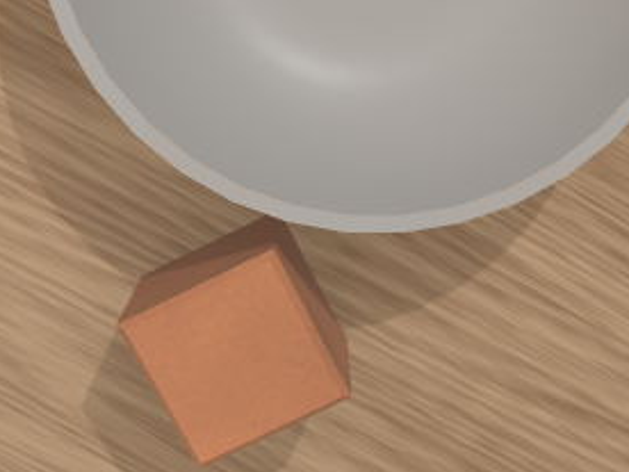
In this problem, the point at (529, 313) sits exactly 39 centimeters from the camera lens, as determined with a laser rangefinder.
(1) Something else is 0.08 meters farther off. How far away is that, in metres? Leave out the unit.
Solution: 0.47
